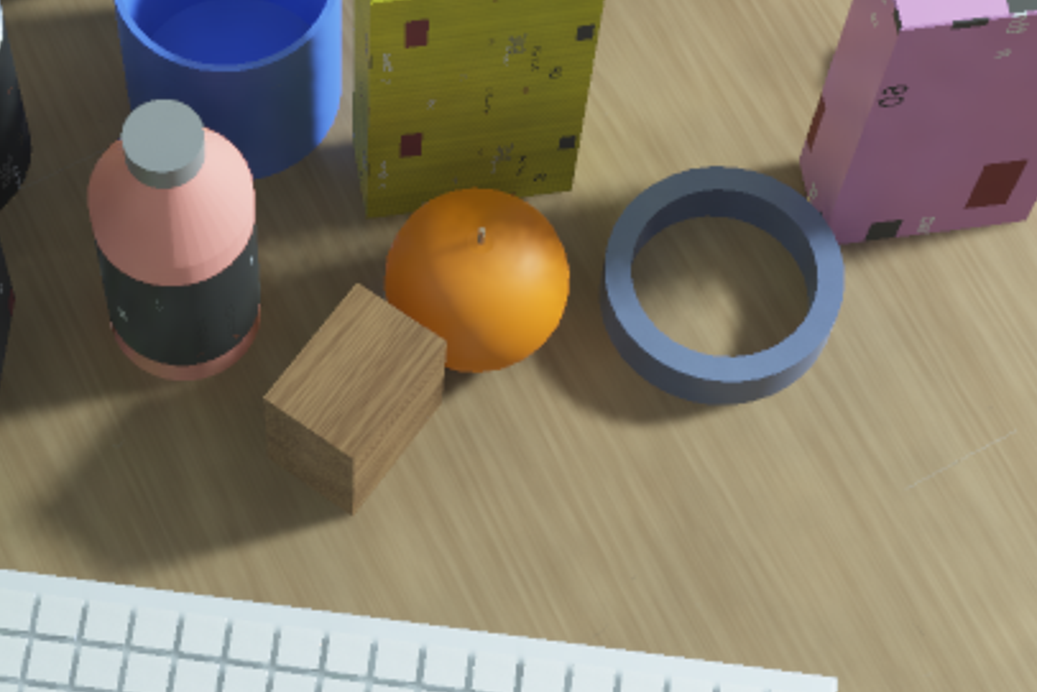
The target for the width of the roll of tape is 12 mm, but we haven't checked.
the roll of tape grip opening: 96 mm.
